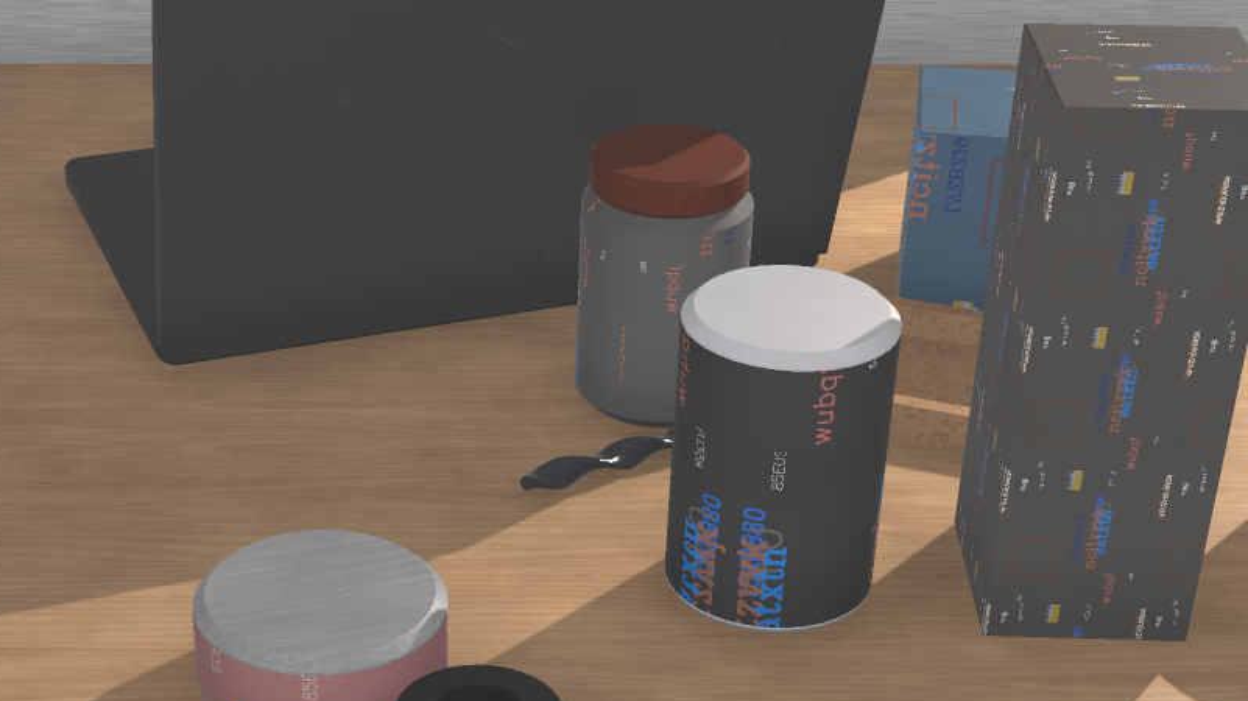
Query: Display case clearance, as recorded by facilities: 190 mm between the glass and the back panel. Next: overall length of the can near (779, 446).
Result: about 126 mm
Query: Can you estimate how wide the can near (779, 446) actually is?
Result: about 72 mm
